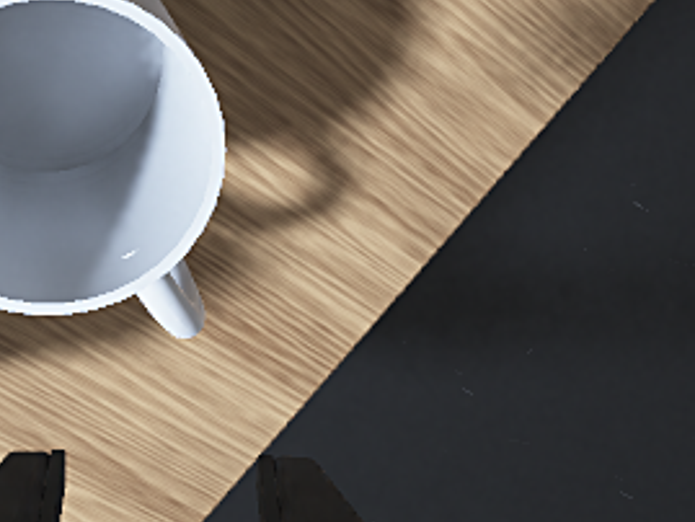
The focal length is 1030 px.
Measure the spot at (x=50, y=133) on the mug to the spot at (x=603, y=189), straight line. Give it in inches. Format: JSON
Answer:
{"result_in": 35.1}
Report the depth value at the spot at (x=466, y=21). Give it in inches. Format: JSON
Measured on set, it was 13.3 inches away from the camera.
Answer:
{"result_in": 13.3}
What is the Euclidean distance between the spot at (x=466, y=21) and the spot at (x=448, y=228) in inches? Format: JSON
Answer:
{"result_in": 2.8}
